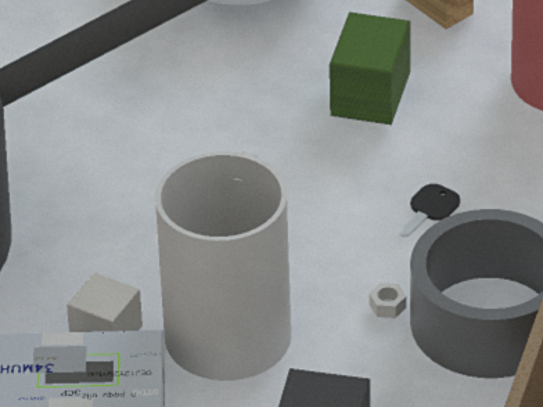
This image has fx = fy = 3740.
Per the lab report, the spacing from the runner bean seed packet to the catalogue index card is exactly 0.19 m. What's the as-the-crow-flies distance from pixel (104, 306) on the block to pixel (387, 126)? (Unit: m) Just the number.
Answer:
0.26
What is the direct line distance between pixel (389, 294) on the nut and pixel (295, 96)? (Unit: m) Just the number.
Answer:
0.2
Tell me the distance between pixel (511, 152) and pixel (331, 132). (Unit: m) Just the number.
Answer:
0.11
